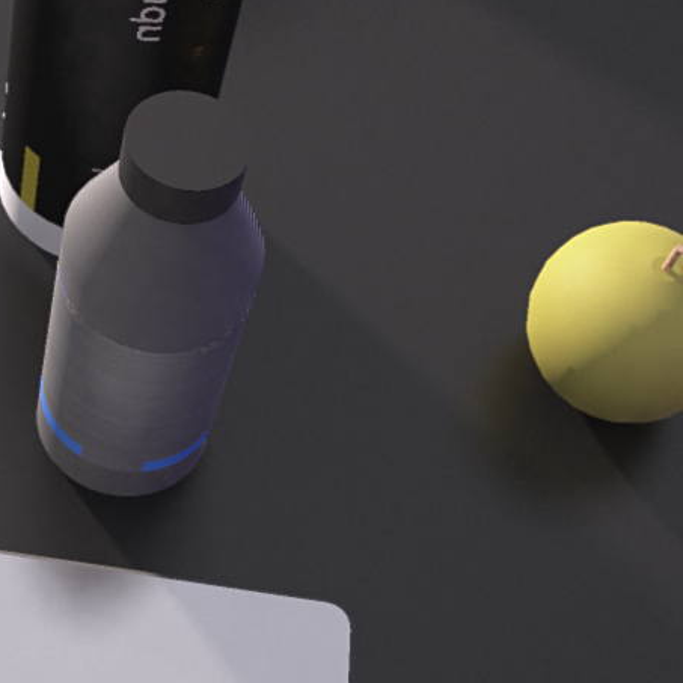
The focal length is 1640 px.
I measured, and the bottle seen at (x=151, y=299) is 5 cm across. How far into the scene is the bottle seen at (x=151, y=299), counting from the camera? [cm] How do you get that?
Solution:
Actual span = 5.0 cm (your figure)
Edge pixels: (57, 263), (244, 322)
Span in the image = sqrt((244 - 57)^2 + (322 - 263)^2) = 196 px
Depth = focal length * actual span / span in the image = 1640 * 5.0 / 196 = 41.8 cm
